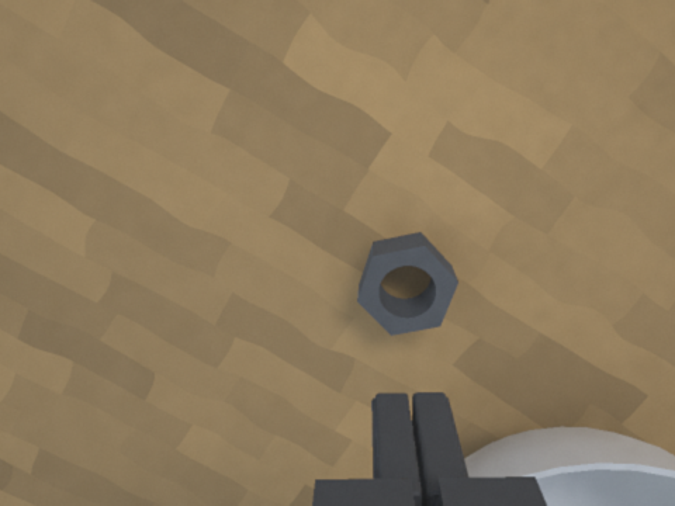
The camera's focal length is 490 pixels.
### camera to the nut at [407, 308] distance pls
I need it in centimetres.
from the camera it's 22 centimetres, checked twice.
22 centimetres

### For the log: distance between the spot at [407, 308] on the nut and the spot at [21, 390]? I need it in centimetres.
around 21 centimetres

